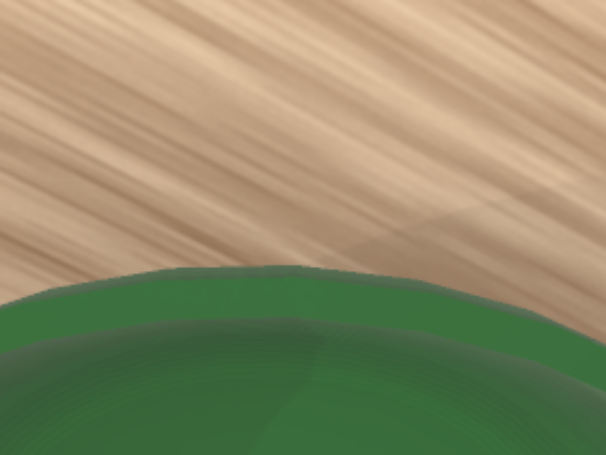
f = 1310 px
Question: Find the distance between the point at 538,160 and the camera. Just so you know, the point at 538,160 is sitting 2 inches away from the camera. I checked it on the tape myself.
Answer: 2 inches.

